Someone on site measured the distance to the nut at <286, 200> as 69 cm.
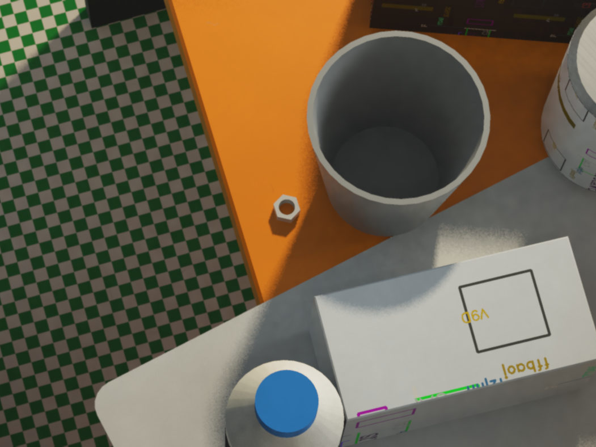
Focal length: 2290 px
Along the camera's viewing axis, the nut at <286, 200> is 69 cm out.
